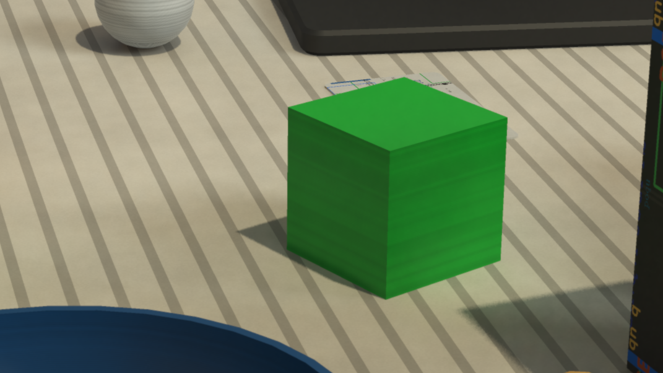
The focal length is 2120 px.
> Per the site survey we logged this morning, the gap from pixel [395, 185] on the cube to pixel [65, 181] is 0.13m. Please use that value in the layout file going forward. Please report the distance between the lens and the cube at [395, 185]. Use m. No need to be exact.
0.56
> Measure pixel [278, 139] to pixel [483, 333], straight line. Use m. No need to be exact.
0.15
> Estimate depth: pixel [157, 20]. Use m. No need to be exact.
0.74
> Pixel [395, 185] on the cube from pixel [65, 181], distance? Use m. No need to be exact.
0.13
